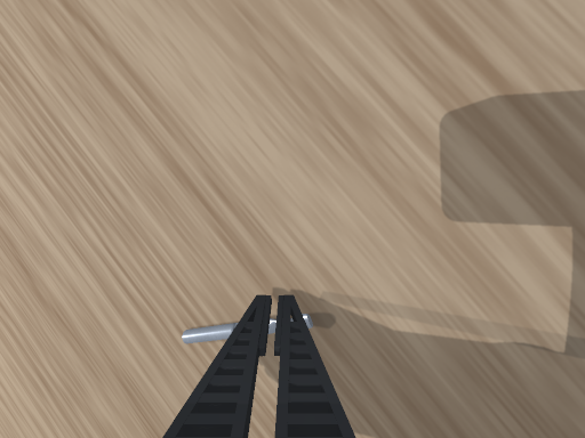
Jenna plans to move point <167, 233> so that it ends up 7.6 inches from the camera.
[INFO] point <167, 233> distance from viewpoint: 6.6 inches
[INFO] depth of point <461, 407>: 5.1 inches
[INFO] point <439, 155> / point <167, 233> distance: 5.2 inches
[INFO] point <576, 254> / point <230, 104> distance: 5.6 inches
